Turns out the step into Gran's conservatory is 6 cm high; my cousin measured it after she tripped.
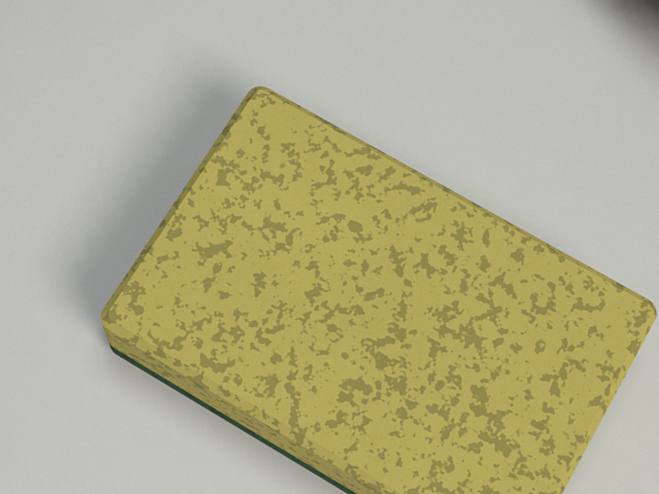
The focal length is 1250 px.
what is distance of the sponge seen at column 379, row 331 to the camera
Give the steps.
Actual size ≈ 7.7 cm
Edges: (298, 464), (451, 189)
Apparent size = √((451 − 298)² + (464 − 189)²) = 315 px
Depth = focal length × actual size ÷ apparent size = 1250 × 7.7 ÷ 315 = 30.6 cm
